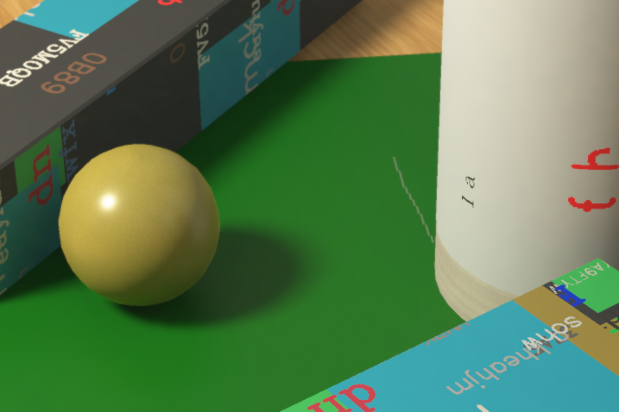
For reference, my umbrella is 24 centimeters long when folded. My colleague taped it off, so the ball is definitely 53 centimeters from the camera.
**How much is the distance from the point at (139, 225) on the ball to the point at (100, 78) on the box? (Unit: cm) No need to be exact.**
8

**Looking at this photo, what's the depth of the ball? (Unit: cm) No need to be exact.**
53

